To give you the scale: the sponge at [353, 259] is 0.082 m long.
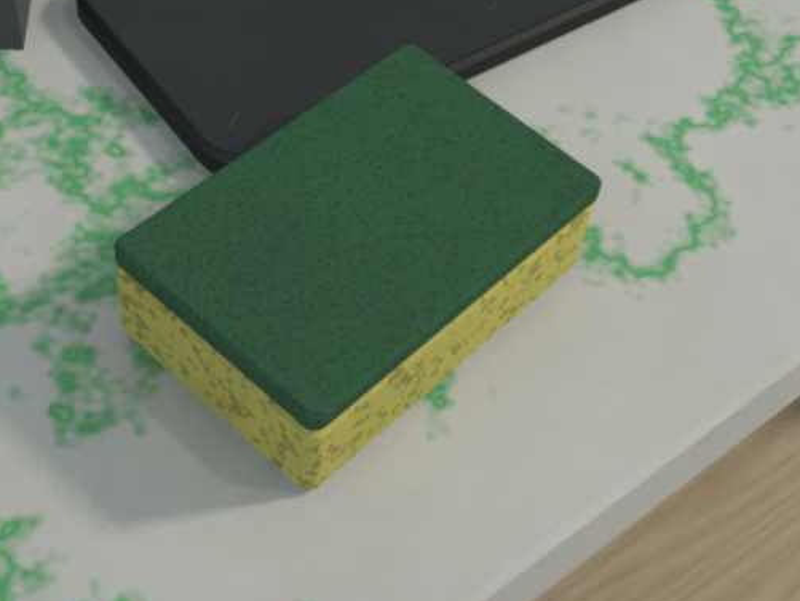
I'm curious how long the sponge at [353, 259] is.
0.082 m.
